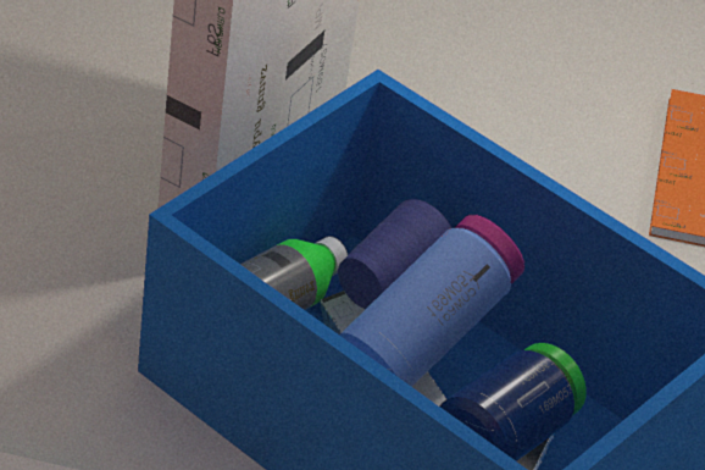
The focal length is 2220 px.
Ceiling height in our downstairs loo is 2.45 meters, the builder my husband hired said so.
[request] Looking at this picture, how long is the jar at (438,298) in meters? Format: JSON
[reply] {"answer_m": 0.14}
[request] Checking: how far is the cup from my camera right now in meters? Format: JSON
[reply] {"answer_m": 1.73}
